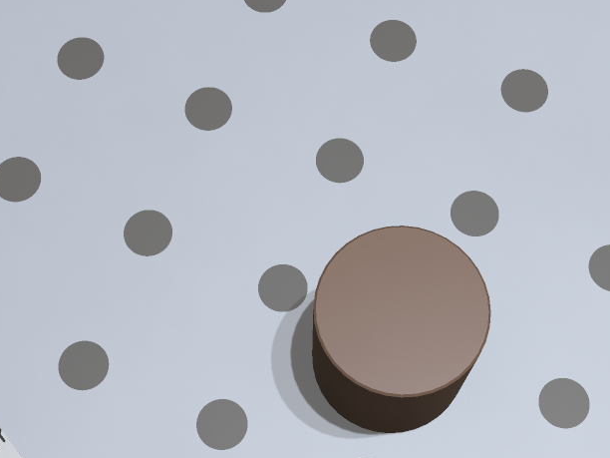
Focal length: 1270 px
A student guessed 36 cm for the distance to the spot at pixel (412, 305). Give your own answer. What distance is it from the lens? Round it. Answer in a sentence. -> The depth at the spot at pixel (412, 305) is 34 cm.
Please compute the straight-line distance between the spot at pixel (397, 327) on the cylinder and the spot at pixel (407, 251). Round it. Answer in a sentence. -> A straight line from the spot at pixel (397, 327) on the cylinder to the spot at pixel (407, 251) would be 2 cm long.
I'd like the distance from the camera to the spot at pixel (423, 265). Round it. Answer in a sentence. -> In camera coordinates, the spot at pixel (423, 265) has a depth of 35 cm.
